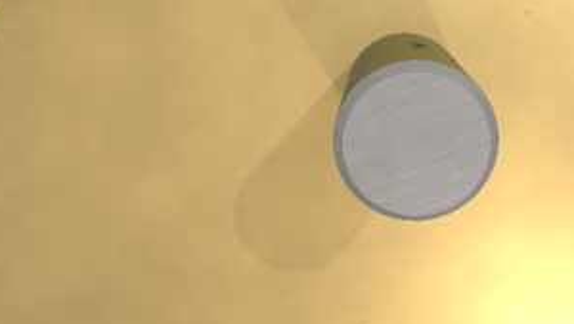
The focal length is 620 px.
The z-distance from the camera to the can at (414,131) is 9.3 inches.
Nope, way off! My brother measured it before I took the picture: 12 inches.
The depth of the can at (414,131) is 12 inches.
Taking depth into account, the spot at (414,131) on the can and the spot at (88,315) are 13.8 inches apart.
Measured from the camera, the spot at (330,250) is 19.8 inches away.
